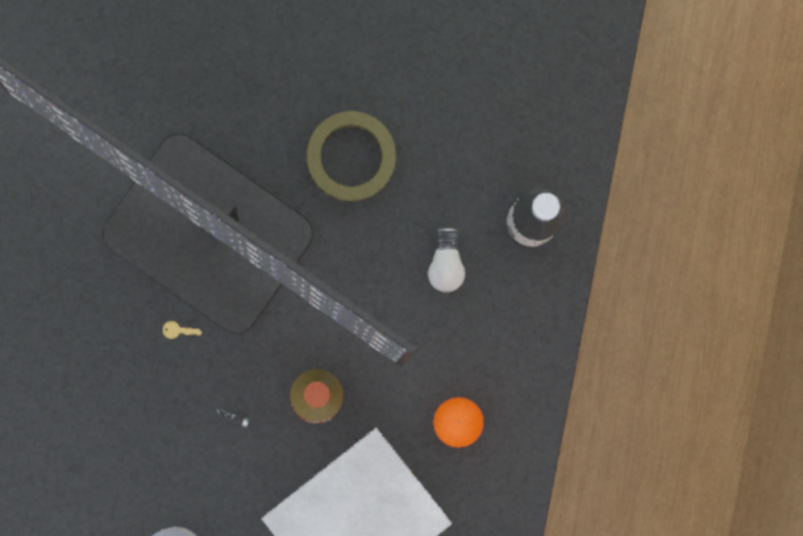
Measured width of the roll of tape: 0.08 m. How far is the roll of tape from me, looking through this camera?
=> Approx. 2.58 m
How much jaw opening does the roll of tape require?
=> 0.08 m
